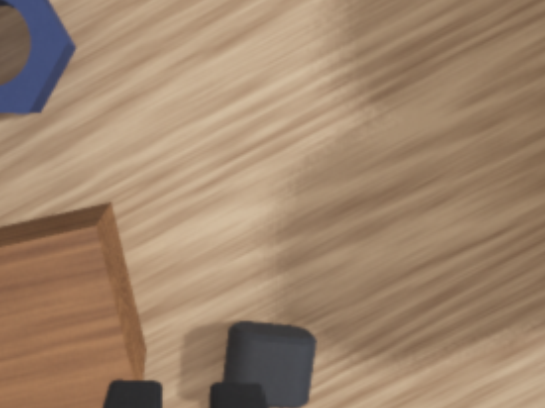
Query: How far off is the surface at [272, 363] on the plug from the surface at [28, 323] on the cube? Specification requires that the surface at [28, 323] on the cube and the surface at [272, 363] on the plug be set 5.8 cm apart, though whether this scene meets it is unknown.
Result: Looks like 7.5 cm.
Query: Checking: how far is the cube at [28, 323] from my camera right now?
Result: The camera is 17.9 cm from the cube at [28, 323].
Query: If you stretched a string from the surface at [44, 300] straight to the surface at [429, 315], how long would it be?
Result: The distance is about 12.4 cm.
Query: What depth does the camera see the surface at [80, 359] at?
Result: Its depth is about 18.2 cm.
